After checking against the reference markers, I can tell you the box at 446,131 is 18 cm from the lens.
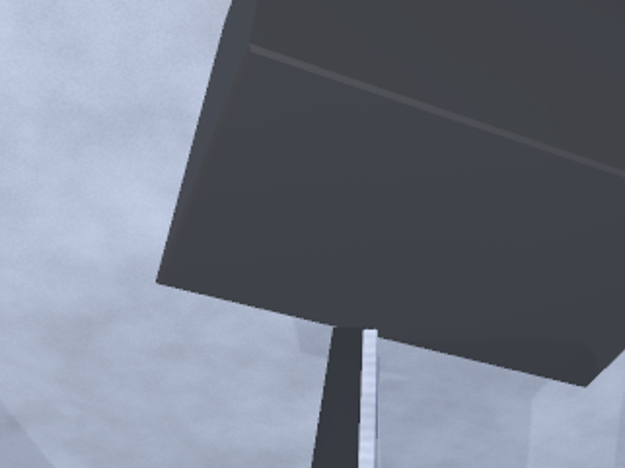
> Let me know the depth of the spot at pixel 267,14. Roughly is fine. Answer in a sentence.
It's 18 cm away.
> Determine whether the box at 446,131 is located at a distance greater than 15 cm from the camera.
Yes.
